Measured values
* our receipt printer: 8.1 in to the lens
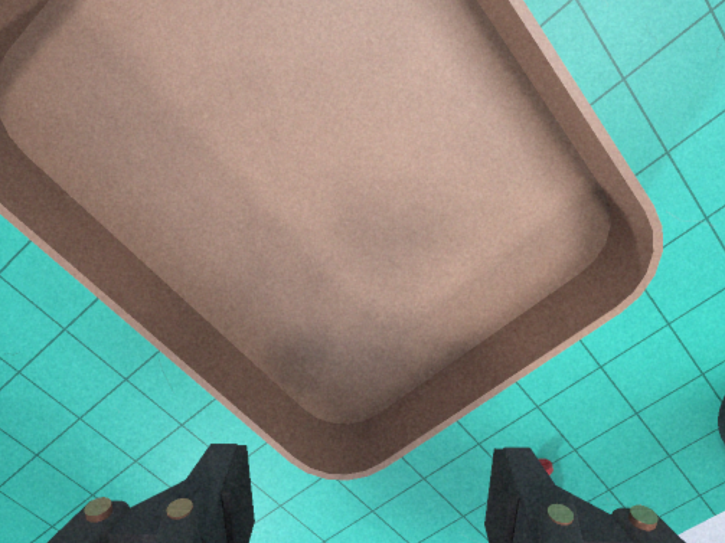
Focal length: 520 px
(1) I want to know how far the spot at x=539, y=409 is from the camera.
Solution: 11.8 in
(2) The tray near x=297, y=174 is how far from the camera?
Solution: 9.8 in
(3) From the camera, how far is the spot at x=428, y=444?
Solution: 12.2 in
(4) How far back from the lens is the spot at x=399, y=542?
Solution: 13.4 in
